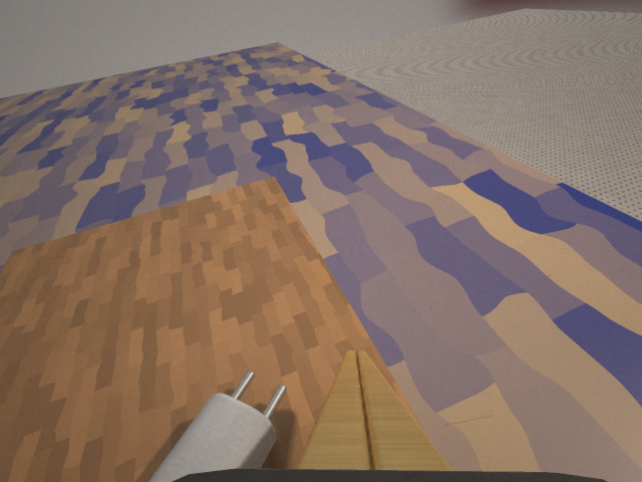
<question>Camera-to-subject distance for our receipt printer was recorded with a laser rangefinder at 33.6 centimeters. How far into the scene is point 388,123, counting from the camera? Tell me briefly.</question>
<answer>The depth of point 388,123 is 44.7 centimeters.</answer>
